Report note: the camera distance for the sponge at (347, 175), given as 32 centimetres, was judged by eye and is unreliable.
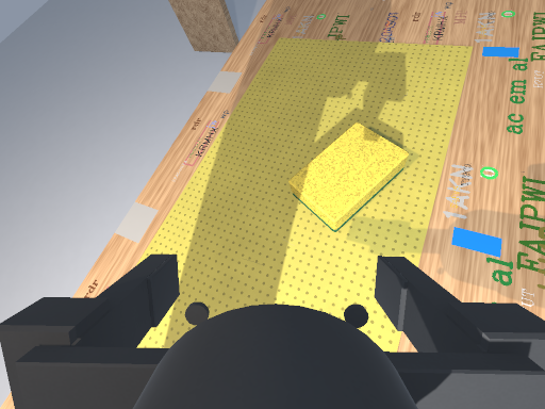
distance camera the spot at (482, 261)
About 23.8 centimetres

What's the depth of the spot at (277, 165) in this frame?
About 33.8 centimetres

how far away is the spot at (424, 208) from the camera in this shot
About 27 centimetres

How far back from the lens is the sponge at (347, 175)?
About 27.2 centimetres

